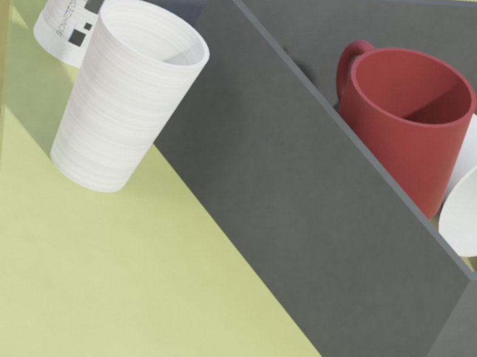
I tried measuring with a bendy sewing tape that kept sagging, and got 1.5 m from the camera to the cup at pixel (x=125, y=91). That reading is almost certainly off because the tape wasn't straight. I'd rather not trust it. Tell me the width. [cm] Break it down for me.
Depth: about 204.1 cm
Edge pixels: (80, 68), (164, 124)
Apparent size = sqrt((164 - 80)^2 + (124 - 68)^2) = 101 px
Focal length: about 3280 px
Real size = depth * apparent size / focal length = 204.1 * 101 / 3280 = 6.3 cm
